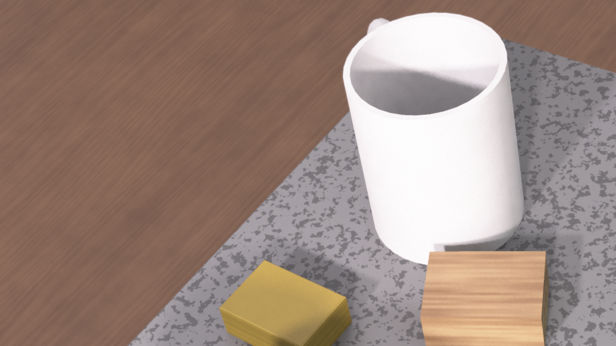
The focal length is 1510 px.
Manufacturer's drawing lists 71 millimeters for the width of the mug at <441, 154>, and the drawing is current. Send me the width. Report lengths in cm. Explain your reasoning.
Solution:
Physical size = 7.1 cm (given)
Answer: 7.1 cm
